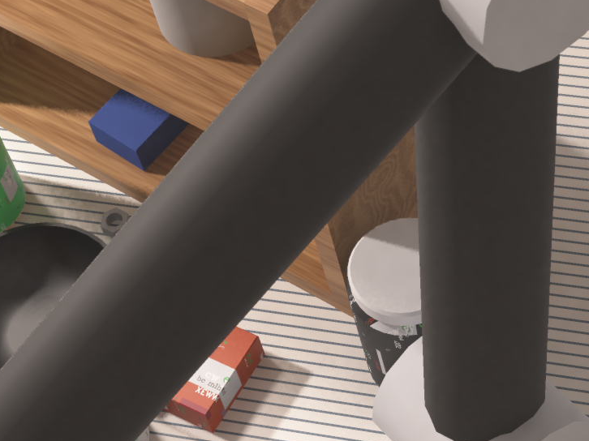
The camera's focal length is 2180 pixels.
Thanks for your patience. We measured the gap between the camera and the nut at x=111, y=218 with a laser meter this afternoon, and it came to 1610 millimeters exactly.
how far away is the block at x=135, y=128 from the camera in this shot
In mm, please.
1602 millimeters

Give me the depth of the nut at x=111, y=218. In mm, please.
1610 millimeters

